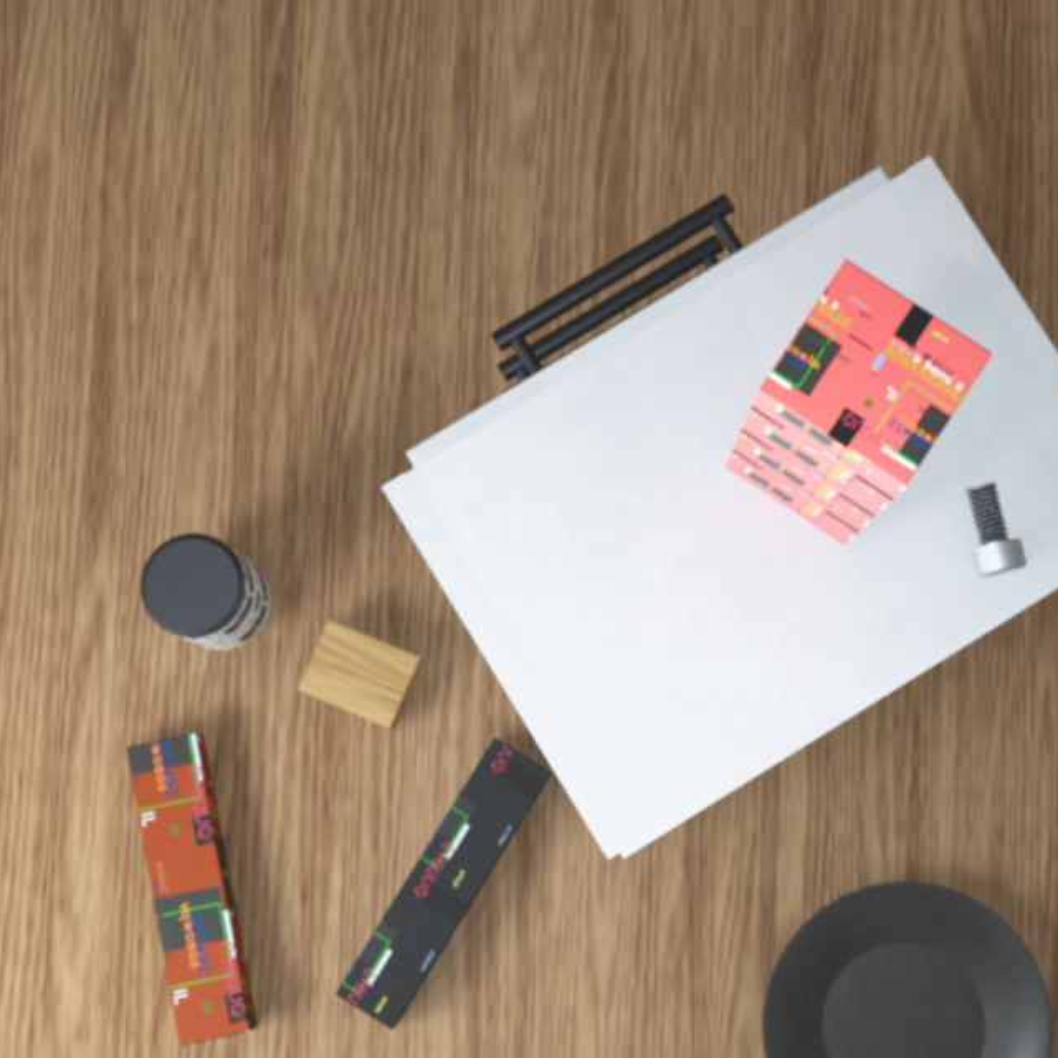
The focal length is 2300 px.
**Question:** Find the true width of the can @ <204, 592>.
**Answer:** approximately 0.065 meters

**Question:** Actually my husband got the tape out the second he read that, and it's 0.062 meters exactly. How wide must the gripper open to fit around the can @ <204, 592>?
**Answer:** 0.062 meters

